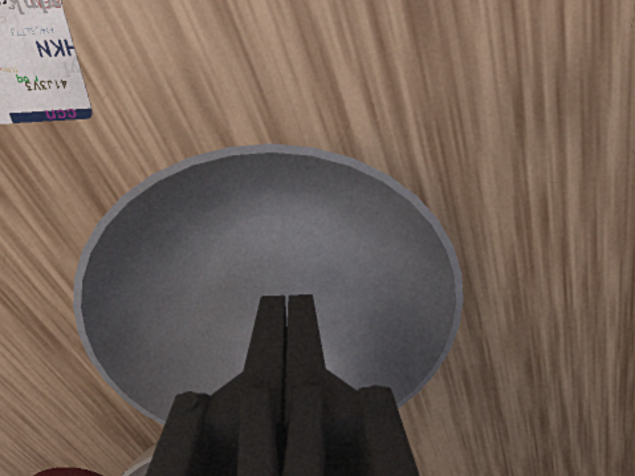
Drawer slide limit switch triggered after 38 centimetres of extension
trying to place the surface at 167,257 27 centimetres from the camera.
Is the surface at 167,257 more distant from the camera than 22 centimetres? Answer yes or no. no
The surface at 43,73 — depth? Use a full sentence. The surface at 43,73 is at a depth of 15 centimetres.
